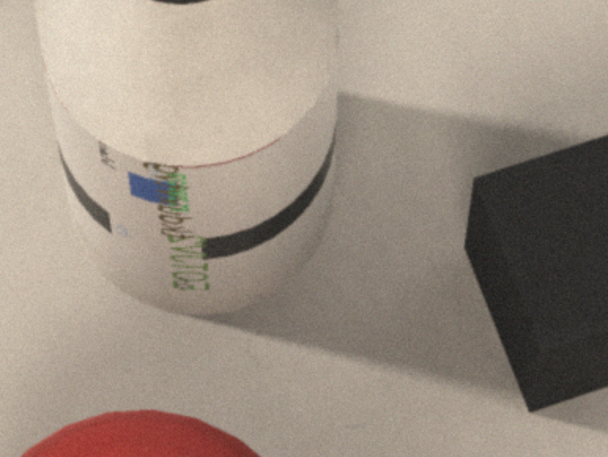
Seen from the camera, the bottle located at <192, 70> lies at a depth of 22 inches.
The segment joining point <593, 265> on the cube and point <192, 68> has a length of 4.1 inches.
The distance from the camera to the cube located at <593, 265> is 24.4 inches.
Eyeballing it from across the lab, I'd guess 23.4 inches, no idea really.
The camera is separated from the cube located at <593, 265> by 24.4 inches.
